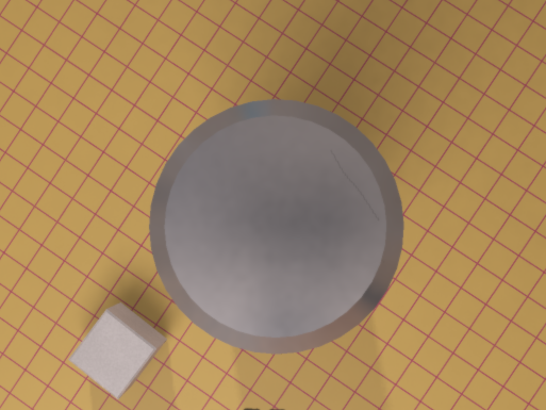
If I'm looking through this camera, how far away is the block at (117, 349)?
approximately 0.262 metres
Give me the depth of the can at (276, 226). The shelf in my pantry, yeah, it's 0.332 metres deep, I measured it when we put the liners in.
approximately 0.15 metres
